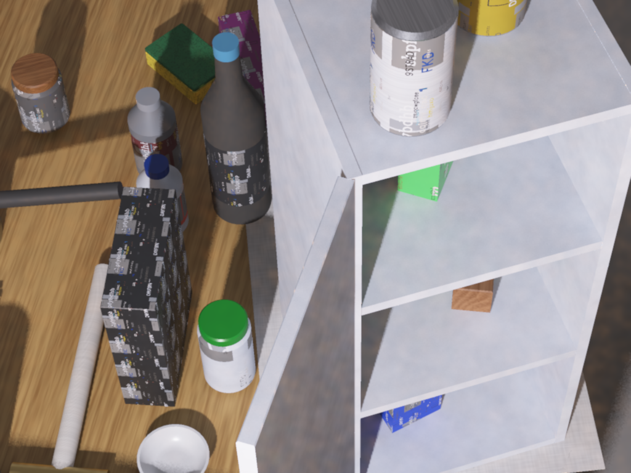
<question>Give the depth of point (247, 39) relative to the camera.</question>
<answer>6.7 feet</answer>
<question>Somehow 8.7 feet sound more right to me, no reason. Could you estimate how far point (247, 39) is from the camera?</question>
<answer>6.7 feet</answer>
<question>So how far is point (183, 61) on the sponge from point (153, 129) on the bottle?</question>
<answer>0.6 feet</answer>
